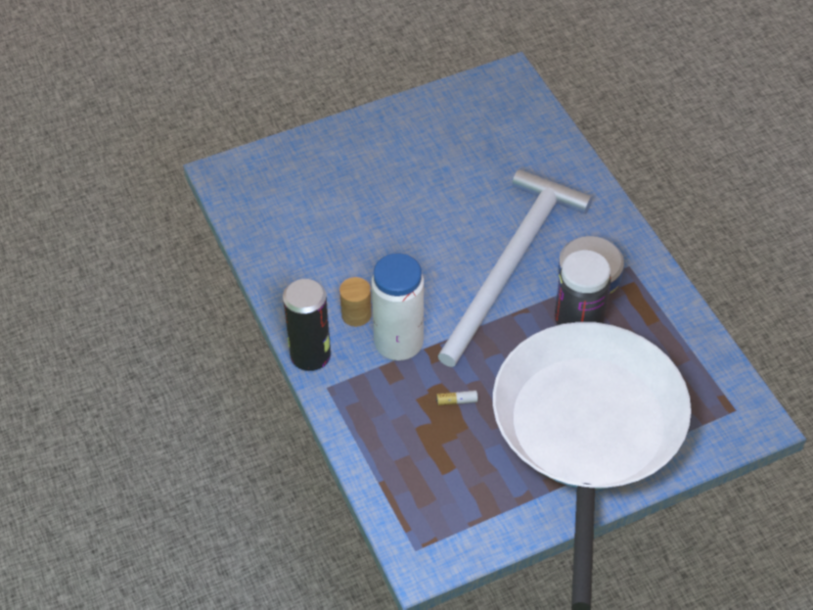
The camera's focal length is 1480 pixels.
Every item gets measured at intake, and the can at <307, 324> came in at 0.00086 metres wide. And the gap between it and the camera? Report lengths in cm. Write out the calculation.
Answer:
0.00086 metres can't be right, so I'll go by the picture.
Actual span ~ 5.1 cm
Edges: (287, 326), (328, 323)
Span in the image = sqrt((328 - 287)**2 + (326 - 323)**2) = 41 px
Distance = focal length * actual span / span in the image = 1480 * 5.1 / 41 = 184.1 cm
